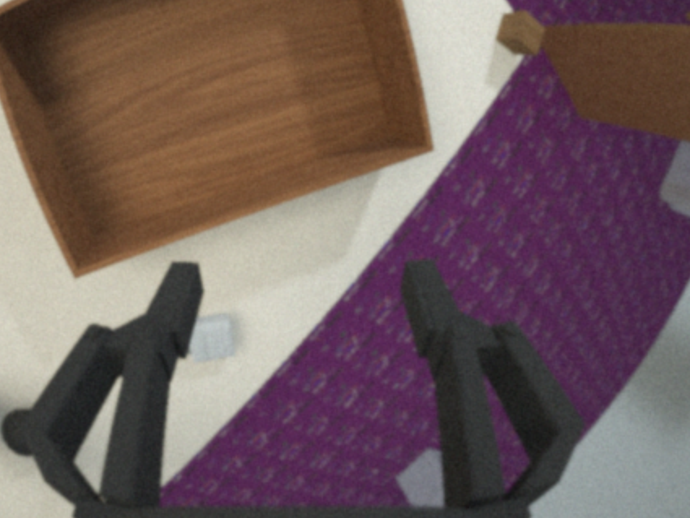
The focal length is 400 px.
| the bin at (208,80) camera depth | 21.5 cm |
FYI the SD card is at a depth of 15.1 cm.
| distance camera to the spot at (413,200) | 30.8 cm |
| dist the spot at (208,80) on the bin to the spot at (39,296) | 19.1 cm |
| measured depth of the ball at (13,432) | 21.6 cm |
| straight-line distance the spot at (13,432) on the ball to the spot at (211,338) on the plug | 18.7 cm |
